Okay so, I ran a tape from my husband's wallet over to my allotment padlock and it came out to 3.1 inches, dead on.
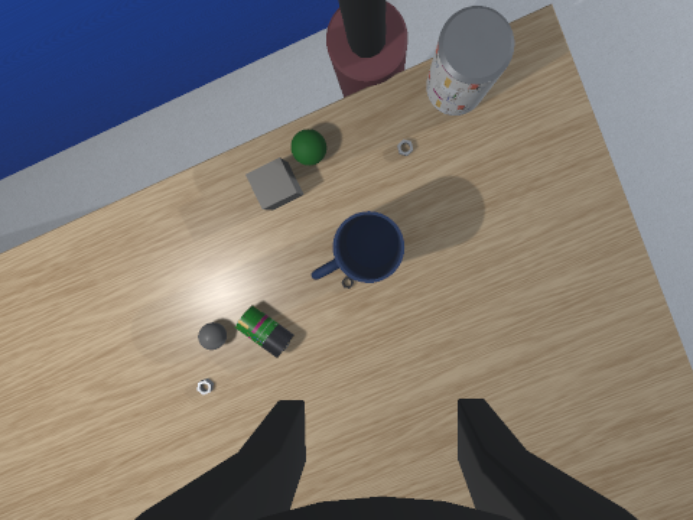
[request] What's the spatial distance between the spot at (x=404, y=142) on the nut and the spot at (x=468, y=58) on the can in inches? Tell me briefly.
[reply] Looks like 5.3 inches.
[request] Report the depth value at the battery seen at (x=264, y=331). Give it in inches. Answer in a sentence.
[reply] The depth is 19.9 inches.
